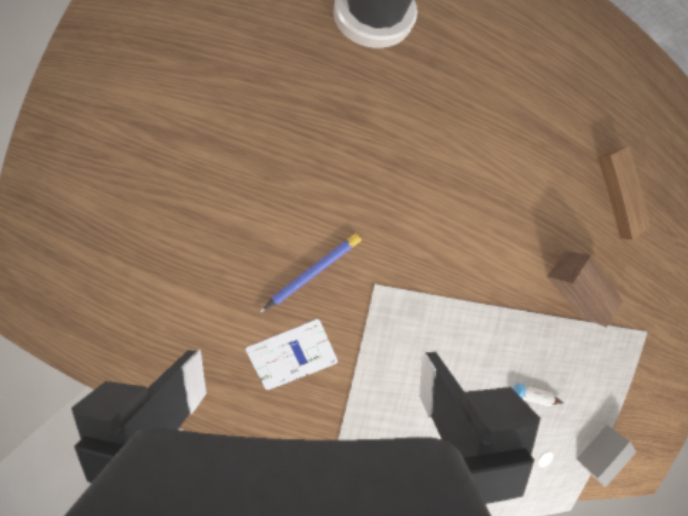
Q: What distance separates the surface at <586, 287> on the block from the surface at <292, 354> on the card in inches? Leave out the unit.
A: 13
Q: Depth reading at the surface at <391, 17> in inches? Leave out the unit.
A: 12
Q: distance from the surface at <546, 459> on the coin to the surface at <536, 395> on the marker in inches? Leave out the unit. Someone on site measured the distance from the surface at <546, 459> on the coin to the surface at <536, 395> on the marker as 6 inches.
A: 6
